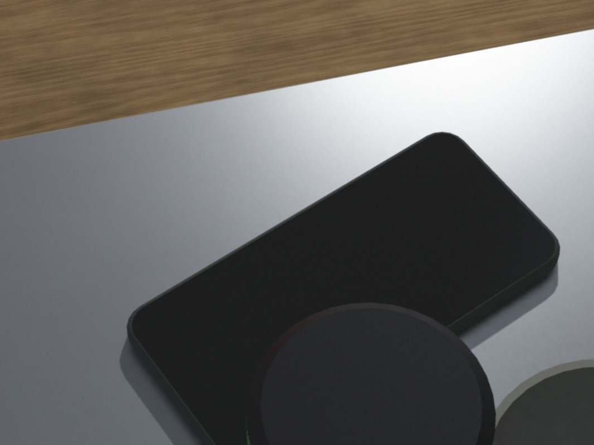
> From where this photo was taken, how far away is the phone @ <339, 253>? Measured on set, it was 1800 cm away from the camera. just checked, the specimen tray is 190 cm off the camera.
I think there's been a mix-up: it looks like 54.3 cm, not 1800 cm.
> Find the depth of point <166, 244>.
approximately 55.5 cm
